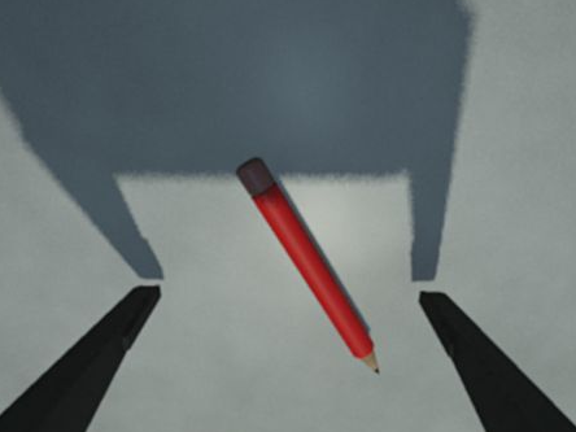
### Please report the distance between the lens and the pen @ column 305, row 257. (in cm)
10cm.

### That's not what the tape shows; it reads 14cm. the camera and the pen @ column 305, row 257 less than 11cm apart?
No.

